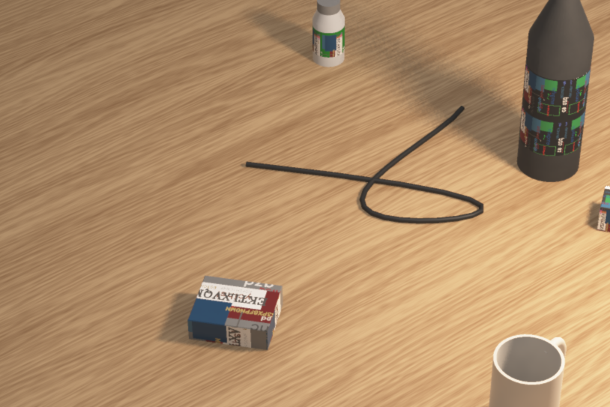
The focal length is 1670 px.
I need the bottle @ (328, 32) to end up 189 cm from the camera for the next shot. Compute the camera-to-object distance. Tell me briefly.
The range from the camera to the bottle @ (328, 32) is 218 cm.
